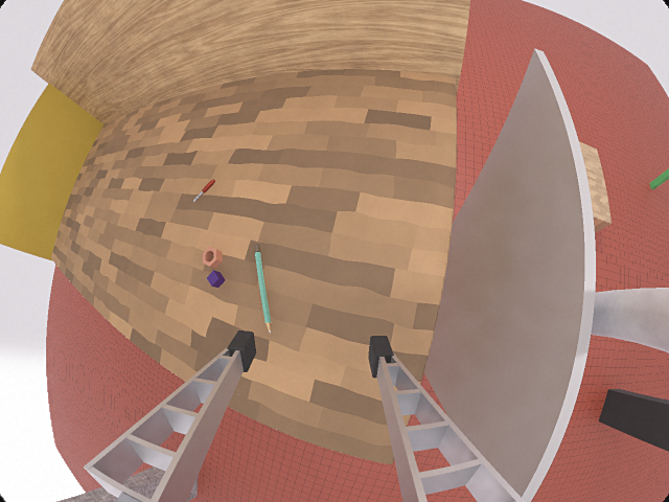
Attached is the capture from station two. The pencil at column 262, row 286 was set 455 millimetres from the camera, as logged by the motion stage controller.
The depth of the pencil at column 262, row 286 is 455 millimetres.
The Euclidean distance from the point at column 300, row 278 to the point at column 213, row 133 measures 500 millimetres.
